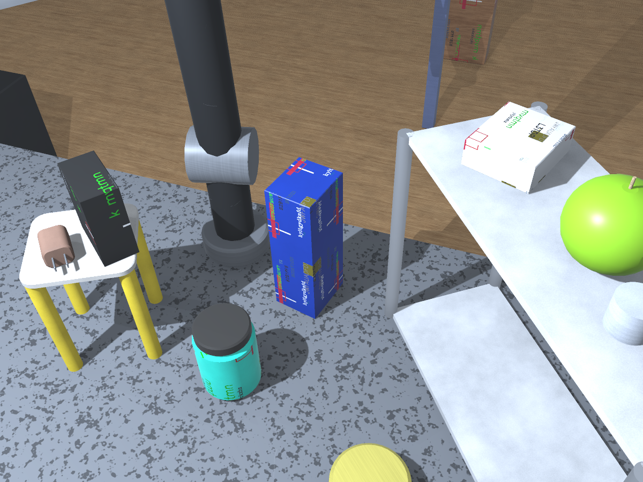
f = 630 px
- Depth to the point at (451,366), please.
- 77.3 centimetres.
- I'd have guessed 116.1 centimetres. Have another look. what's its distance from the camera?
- 77.3 centimetres.
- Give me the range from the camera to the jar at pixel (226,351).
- 68.7 centimetres.
